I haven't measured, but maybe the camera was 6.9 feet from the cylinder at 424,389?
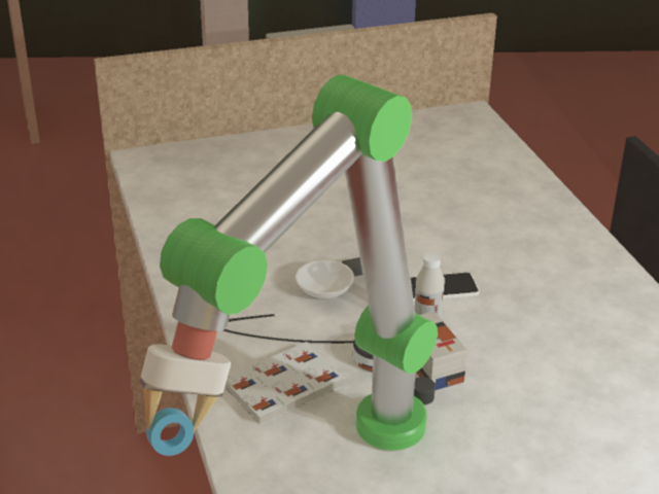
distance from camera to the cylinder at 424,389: 6.1 feet
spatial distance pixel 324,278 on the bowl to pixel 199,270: 2.9 feet
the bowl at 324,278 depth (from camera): 7.1 feet
